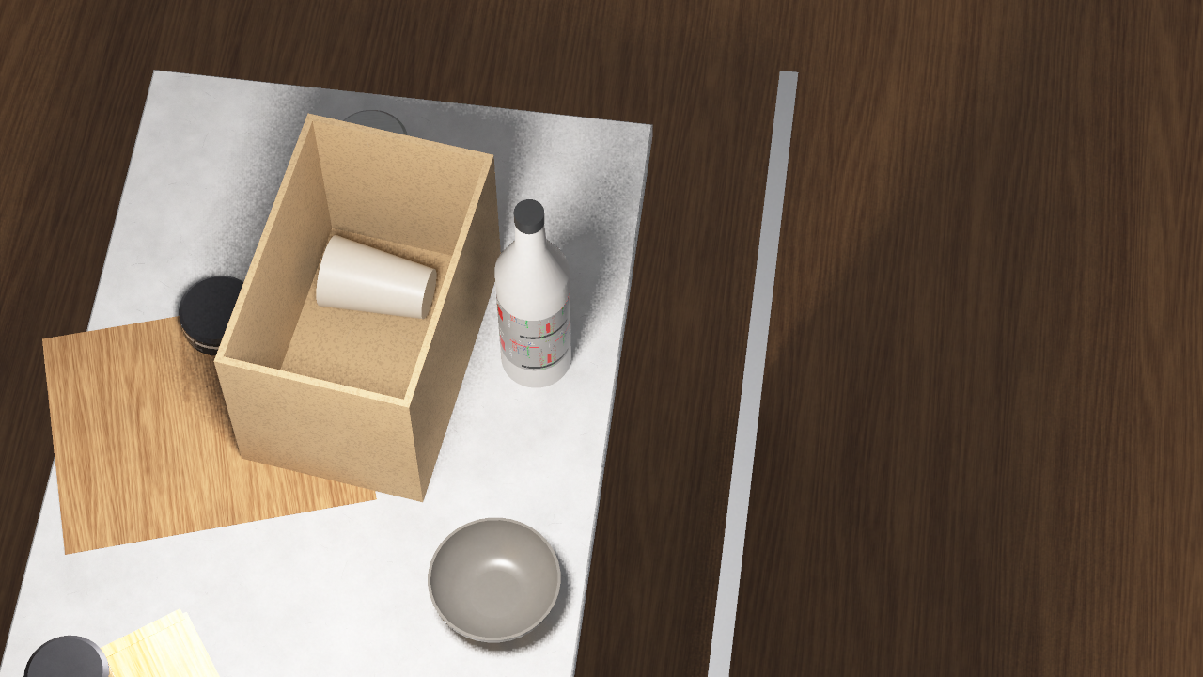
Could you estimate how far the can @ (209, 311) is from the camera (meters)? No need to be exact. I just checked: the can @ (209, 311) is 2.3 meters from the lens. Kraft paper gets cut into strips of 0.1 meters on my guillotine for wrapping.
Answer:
2.3
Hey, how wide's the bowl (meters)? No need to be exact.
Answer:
0.1
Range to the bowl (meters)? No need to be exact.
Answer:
2.2
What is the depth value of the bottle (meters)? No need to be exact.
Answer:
2.2
